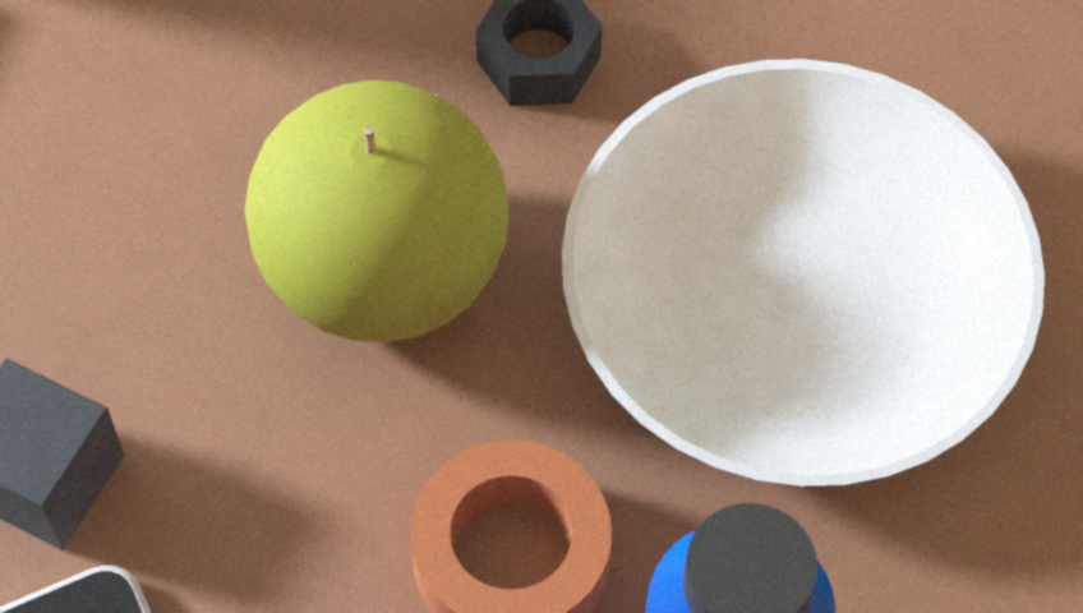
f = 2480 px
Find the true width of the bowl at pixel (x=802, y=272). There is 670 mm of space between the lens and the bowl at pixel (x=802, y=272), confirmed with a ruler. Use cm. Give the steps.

Distance from the camera = 67.0 cm (from the question)
Endpoints: (564, 242), (1042, 302)
Size in pixels = sqrt((1042 - 564)**2 + (302 - 242)**2) = 482 px
True size = distance from the camera * size in pixels / focal length = 67.0 * 482 / 2480 = 13.0 cm
